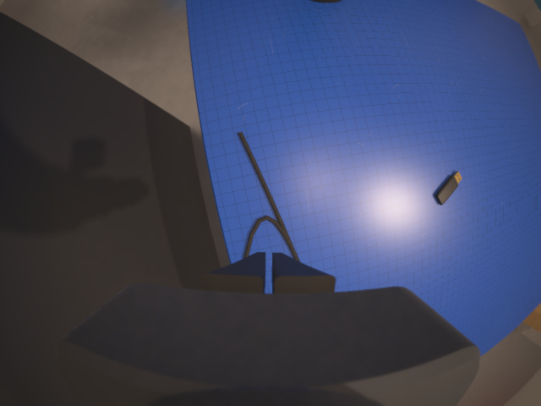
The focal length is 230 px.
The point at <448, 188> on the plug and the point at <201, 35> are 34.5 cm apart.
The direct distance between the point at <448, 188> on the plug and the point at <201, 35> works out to 34.5 cm.
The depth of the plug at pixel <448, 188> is 21.6 cm.
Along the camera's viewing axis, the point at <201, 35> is 21 cm out.
